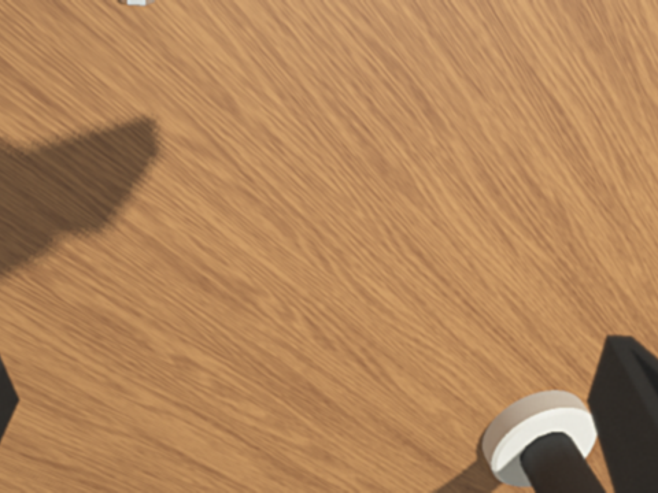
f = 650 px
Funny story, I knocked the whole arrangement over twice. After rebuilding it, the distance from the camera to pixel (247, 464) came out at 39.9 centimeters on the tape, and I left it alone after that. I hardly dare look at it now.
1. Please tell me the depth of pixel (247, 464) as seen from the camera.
39.9 centimeters
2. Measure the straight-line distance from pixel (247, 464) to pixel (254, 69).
~24.3 centimeters
